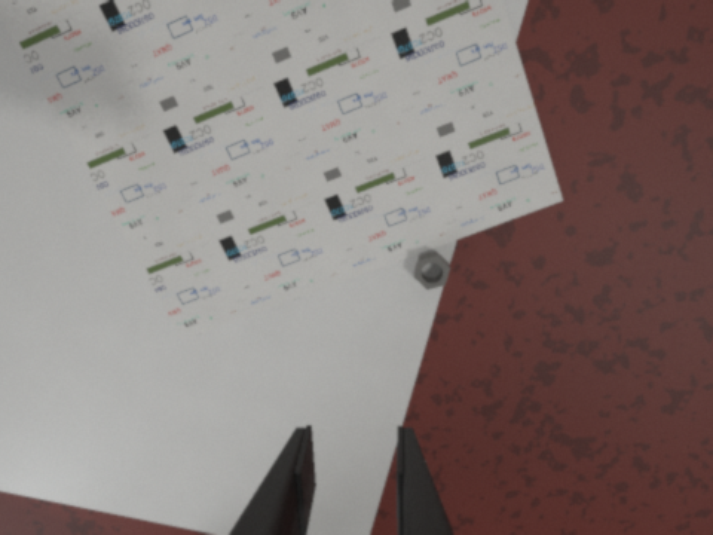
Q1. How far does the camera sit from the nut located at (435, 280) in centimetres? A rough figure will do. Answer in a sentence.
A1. The distance between the lens and the nut located at (435, 280) is 29 cm.

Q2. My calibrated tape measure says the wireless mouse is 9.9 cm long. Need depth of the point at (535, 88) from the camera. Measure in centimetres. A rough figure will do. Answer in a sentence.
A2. The distance between the lens and the point at (535, 88) is 26 cm.

